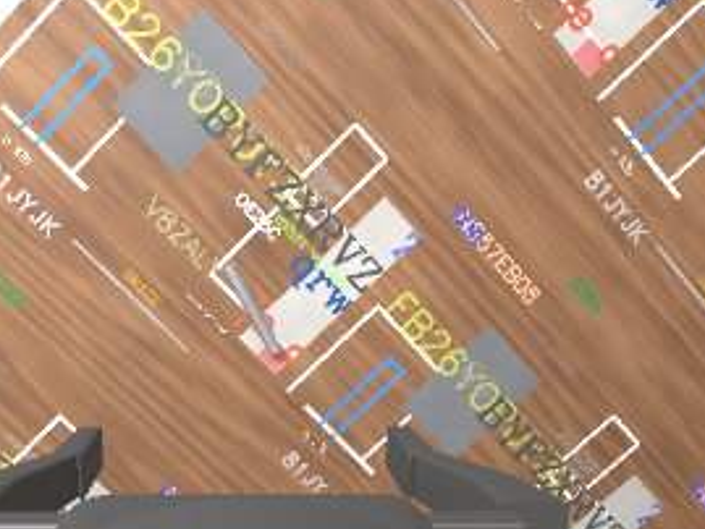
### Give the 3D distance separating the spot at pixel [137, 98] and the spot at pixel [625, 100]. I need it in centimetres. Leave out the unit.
21.7

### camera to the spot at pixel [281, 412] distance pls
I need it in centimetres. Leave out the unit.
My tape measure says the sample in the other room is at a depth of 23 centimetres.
25.4

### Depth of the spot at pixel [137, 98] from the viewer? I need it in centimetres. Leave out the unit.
22.9

